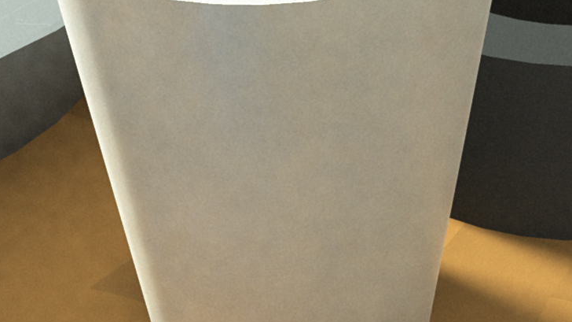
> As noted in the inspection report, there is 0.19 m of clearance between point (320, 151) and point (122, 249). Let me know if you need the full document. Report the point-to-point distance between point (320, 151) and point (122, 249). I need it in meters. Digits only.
0.19
